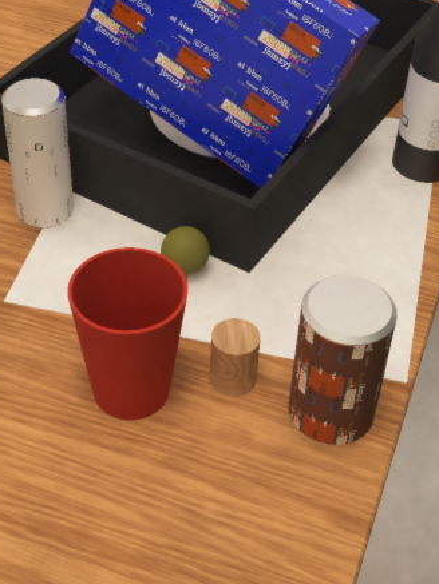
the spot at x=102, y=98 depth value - 108.1 cm
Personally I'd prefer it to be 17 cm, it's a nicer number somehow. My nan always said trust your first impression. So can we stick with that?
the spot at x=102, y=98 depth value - 108.1 cm
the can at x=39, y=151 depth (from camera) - 87.4 cm
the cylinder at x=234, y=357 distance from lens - 78.3 cm
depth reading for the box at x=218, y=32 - 88.8 cm
